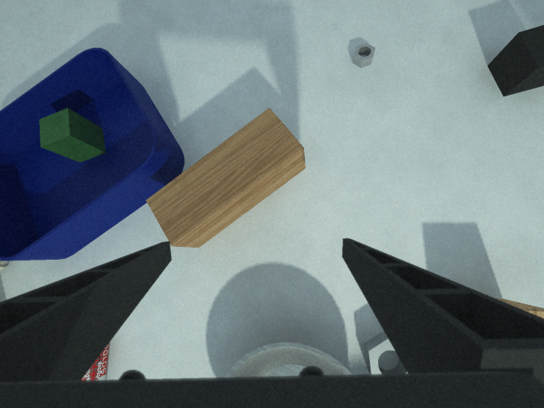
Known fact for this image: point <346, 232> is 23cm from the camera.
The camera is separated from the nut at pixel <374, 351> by 19cm.
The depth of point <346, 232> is 23cm.
